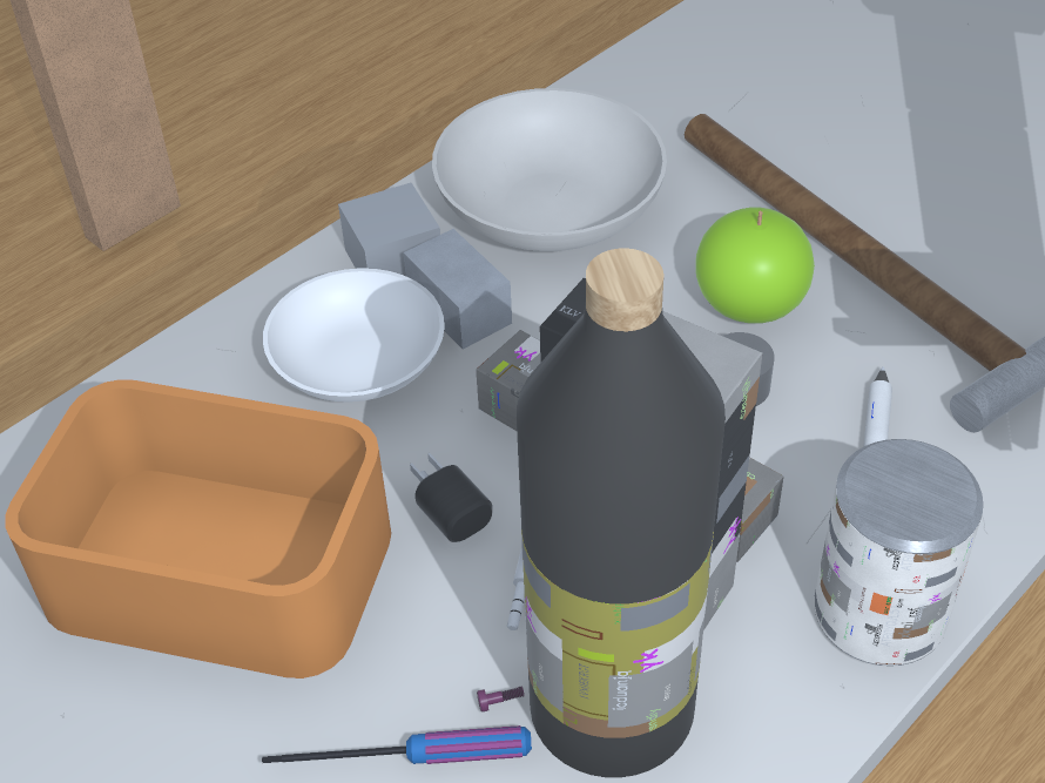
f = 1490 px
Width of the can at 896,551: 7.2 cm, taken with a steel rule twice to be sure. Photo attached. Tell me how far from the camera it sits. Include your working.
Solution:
True size = 7.2 cm (given)
Edge pixels: (825, 538), (965, 566)
Size in the image = sqrt((965 - 825)**2 + (566 - 538)**2) = 143 px
Depth = focal length * true size / size in the image = 1490 * 7.2 / 143 = 75.0 cm
